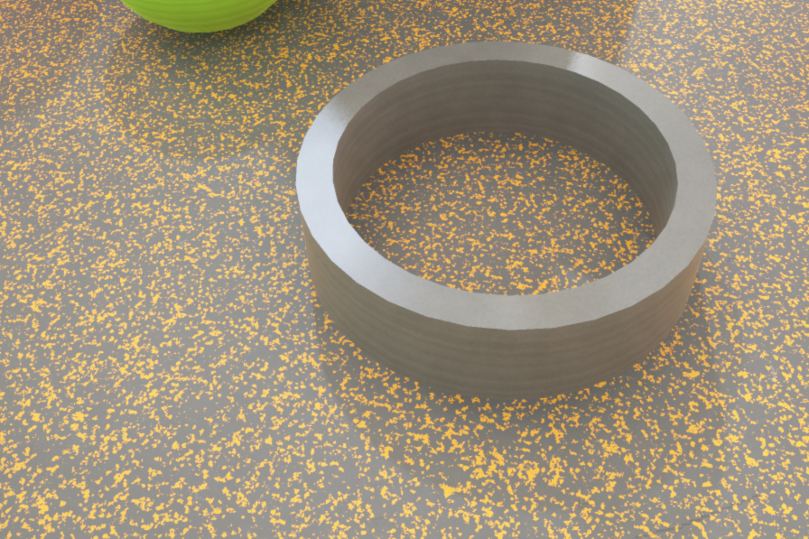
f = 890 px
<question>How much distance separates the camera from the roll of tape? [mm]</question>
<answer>167 mm</answer>
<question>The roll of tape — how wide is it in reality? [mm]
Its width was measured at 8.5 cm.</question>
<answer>85 mm</answer>
